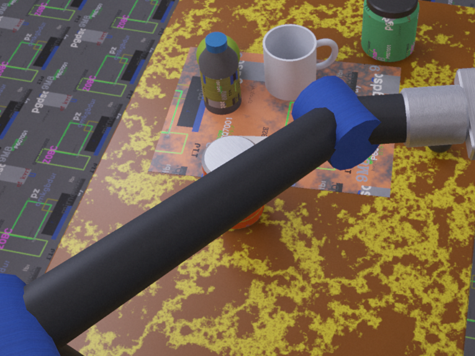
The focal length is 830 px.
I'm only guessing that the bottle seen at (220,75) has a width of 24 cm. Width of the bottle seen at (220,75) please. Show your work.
Depth ≈ 116.4 cm
Edge pixels: (200, 75), (238, 70)
Size in pixels = sqrt((238 - 200)^2 + (75 - 70)^2) = 38 px
Real size = depth * size in pixels / focal length = 116.4 * 38 / 830 = 5.3 cm
